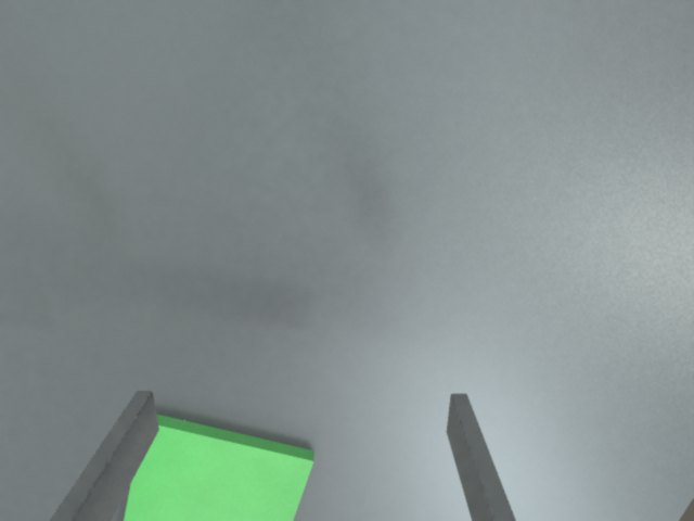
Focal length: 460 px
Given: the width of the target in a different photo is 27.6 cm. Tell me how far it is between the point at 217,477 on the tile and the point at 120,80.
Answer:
13.4 cm.
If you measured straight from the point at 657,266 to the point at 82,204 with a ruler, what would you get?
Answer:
18 cm.
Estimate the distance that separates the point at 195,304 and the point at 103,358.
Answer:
3.9 cm.
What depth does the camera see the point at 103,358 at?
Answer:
15.5 cm.
